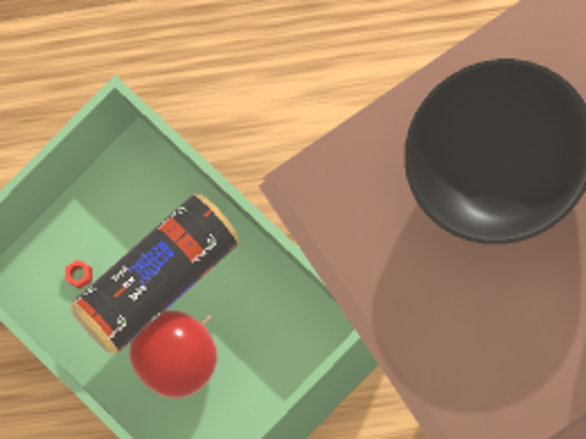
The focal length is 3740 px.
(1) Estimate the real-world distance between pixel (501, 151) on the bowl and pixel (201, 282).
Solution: approx 0.66 m
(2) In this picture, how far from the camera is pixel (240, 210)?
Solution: The depth is 2.95 m.
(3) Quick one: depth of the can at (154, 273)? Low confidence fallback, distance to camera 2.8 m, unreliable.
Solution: 2.86 m, roughly.
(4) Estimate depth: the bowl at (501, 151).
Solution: It's roughly 2.34 m from the lens.
